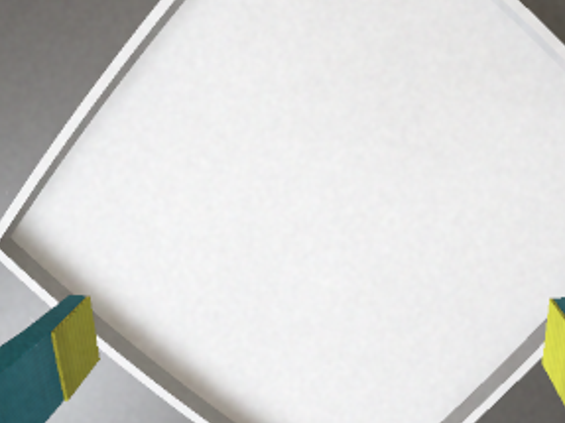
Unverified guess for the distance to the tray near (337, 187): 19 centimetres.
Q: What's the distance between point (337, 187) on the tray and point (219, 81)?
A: ~6.2 centimetres
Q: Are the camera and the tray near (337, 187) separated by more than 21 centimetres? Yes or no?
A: yes
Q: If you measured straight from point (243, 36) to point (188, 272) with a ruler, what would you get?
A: ~9.9 centimetres
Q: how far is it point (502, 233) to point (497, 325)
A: ~4.1 centimetres
